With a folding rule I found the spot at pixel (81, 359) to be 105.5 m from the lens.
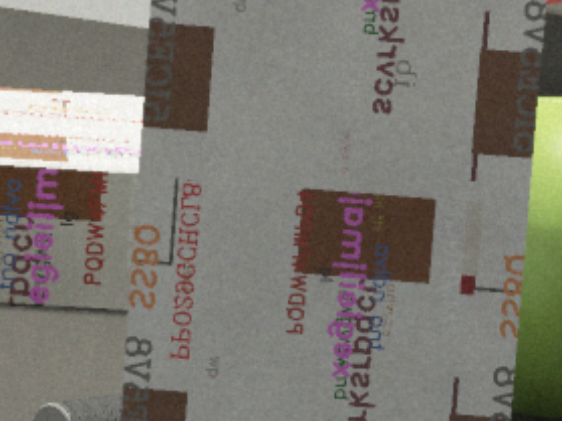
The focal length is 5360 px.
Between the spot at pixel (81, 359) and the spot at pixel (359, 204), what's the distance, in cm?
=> about 32.5 cm
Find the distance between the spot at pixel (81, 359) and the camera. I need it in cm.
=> 105.5 m can't be right. It looks like about 105.5 cm.
